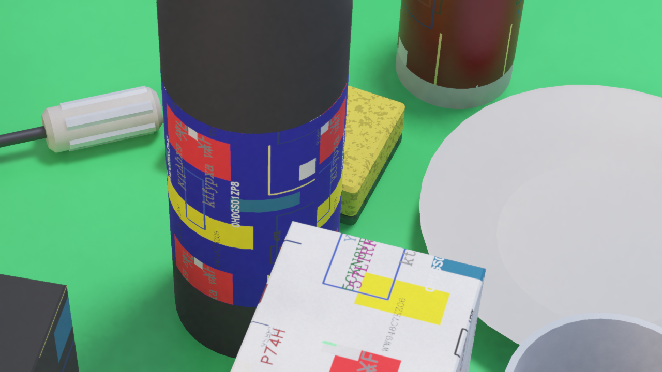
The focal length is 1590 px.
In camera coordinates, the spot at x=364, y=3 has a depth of 89.4 cm.
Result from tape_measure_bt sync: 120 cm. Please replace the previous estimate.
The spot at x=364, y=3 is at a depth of 120 cm.
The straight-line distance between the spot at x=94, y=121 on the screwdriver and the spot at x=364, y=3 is 24.6 cm.
